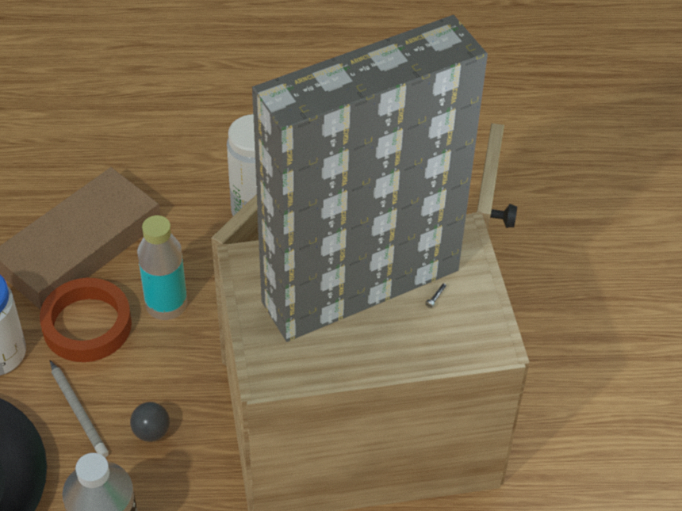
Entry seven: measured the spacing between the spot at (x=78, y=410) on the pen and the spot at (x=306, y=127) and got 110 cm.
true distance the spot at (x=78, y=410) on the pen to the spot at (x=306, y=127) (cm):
110
